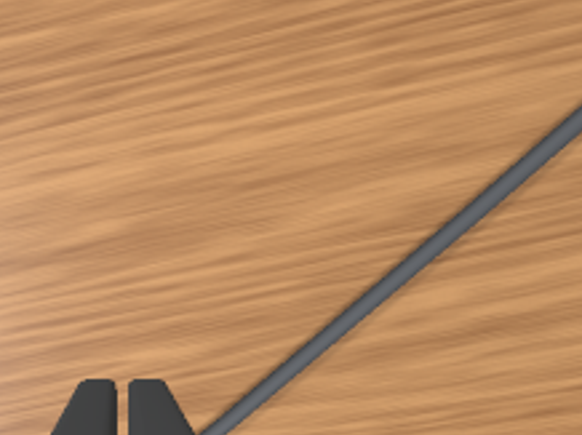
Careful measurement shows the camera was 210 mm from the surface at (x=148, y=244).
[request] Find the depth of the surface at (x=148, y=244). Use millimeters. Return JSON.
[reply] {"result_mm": 210}
